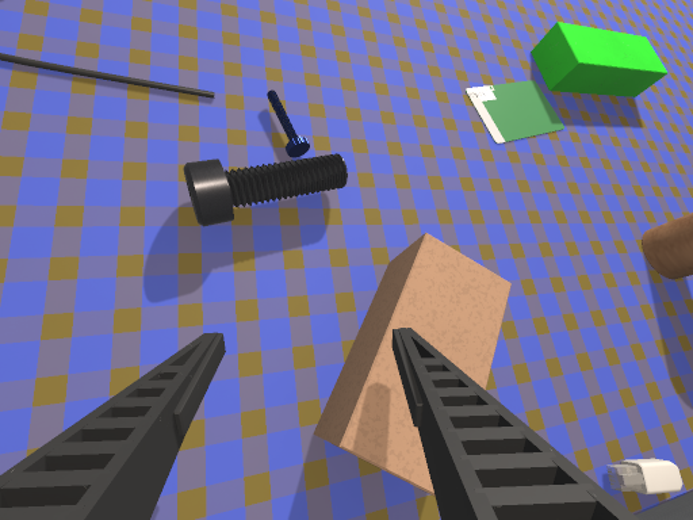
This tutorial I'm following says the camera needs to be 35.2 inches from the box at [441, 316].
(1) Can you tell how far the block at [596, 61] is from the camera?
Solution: 11.8 inches
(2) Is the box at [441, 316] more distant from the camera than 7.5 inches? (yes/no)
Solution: No
